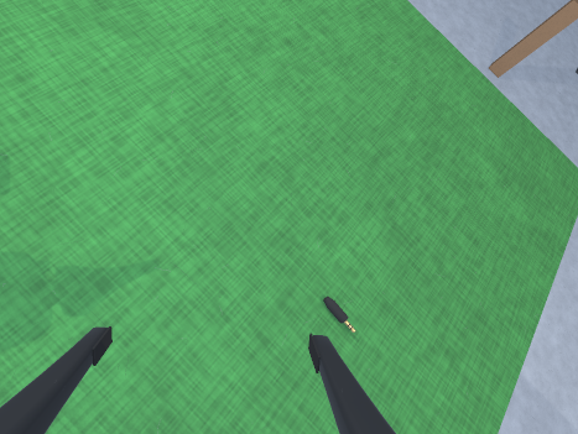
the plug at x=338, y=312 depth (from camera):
31 centimeters.
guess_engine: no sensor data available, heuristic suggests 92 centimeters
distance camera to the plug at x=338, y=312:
31 centimeters.
